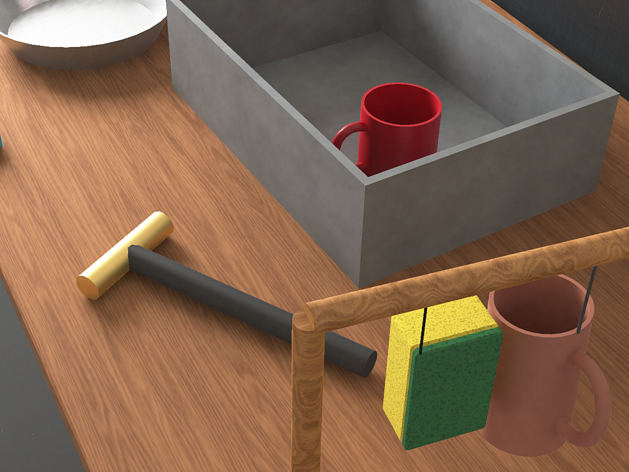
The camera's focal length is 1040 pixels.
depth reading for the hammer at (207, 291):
36.6 inches
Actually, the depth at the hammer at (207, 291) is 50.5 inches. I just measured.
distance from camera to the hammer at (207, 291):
50.5 inches
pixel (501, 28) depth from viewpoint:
61.2 inches
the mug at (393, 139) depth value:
55.7 inches
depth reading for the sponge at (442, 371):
33.9 inches
